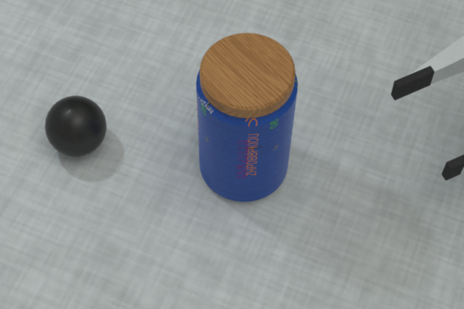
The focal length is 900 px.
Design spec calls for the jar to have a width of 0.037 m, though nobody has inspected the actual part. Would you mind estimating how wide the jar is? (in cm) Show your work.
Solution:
Depth ≈ 74.2 cm
Endpoints: (197, 117), (293, 117)
Apparent size = 293 - 197 = 96 px
Physical size = depth * apparent size / focal length = 74.2 * 96 / 900 = 7.9 cm
